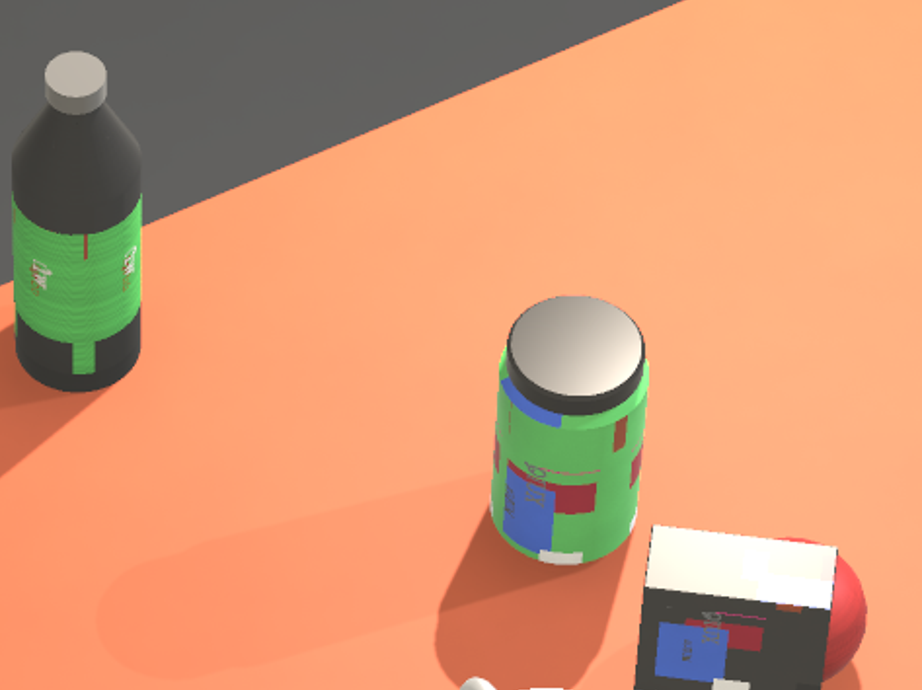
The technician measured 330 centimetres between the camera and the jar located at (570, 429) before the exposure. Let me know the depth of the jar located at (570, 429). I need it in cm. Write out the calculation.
Depth ≈ 330.0 cm (your figure)
No estimate is needed, so the answer is 330.0 cm.
